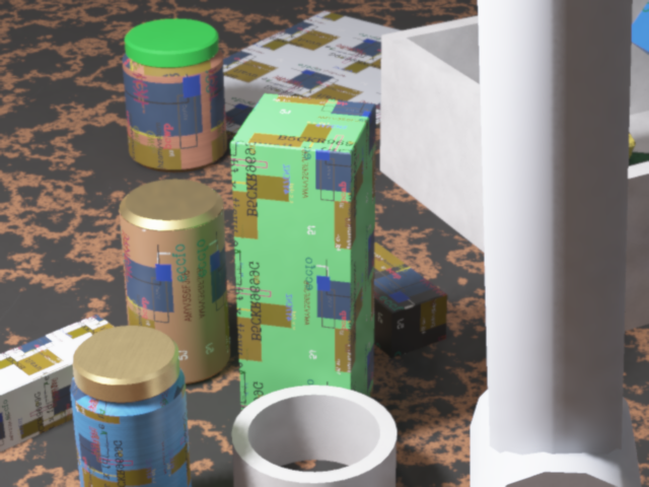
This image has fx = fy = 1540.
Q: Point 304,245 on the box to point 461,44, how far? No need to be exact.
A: roughly 17 inches
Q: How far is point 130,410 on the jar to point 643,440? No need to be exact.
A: roughly 13 inches
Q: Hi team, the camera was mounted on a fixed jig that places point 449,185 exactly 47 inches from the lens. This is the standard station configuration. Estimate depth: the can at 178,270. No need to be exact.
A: roughly 38 inches
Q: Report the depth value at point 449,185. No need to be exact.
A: 47 inches
